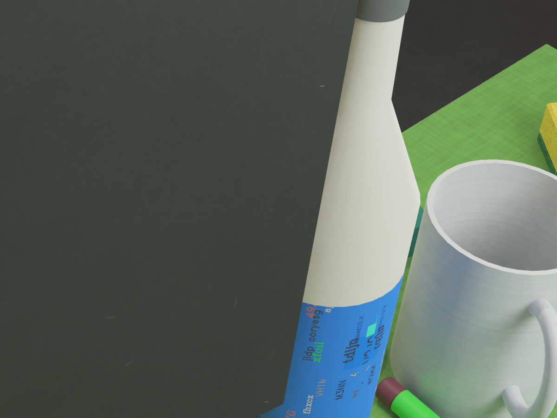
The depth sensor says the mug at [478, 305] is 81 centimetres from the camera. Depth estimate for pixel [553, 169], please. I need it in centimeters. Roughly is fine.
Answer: 104
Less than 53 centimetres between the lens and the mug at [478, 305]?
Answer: nope
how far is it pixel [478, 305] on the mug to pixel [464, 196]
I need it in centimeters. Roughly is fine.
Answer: 8
